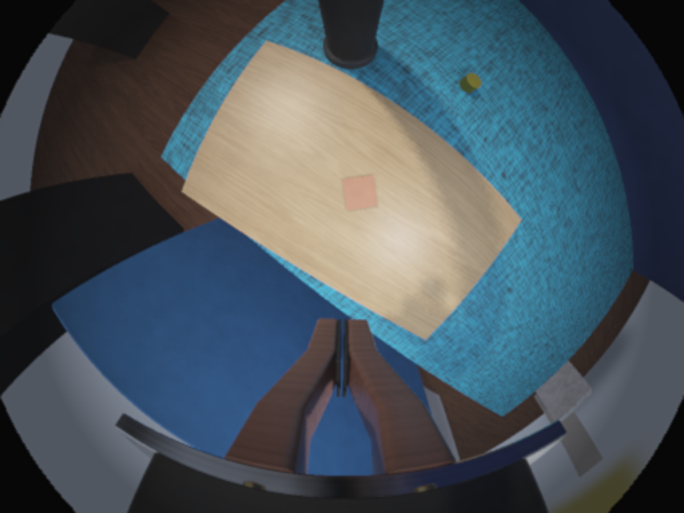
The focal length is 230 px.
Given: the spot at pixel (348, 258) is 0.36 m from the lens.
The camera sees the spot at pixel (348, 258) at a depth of 0.36 m.
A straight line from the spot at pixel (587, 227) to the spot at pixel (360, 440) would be 0.81 m long.
